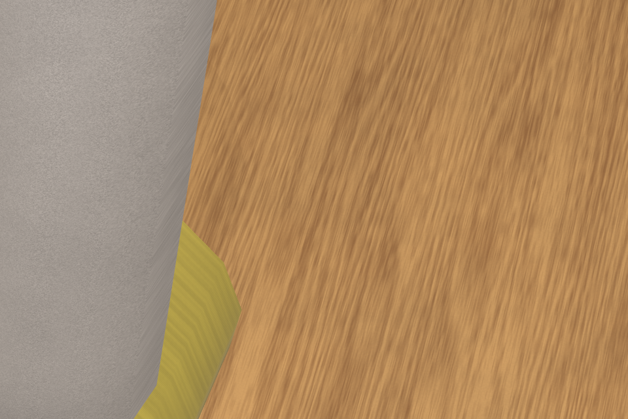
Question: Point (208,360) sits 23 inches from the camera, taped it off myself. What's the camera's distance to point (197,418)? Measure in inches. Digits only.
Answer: 23.3

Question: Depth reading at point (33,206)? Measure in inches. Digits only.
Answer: 18

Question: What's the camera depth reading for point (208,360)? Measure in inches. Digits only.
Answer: 23

